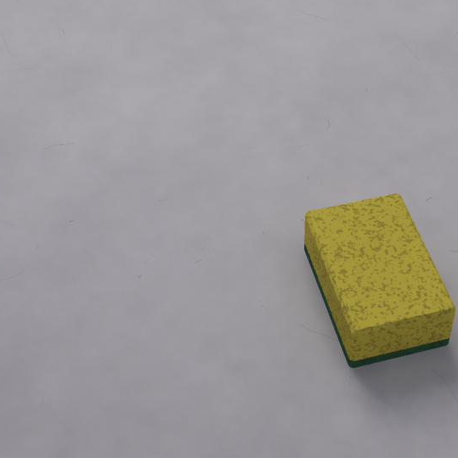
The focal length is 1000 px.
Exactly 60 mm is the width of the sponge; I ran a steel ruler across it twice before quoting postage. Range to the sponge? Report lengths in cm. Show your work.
Physical size = 6.0 cm (from the question)
Endpoints: (323, 299), (430, 257)
Size in pixels = √((430 − 323)² + (299 − 257)²) = 115 px
Distance from the camera = focal length × physical size ÷ size in pixels = 1000 × 6.0 ÷ 115 = 52.2 cm
